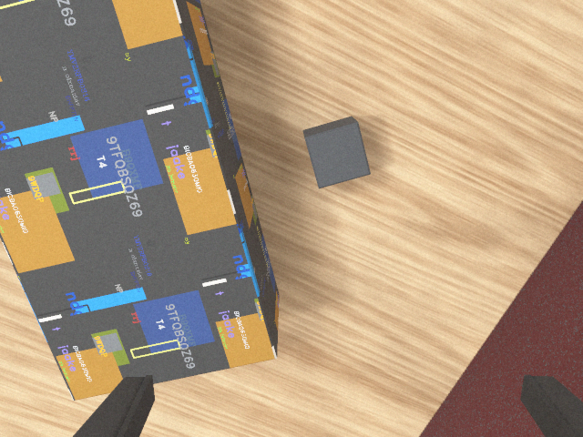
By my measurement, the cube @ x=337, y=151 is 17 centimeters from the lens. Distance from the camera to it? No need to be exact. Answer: 17 centimeters
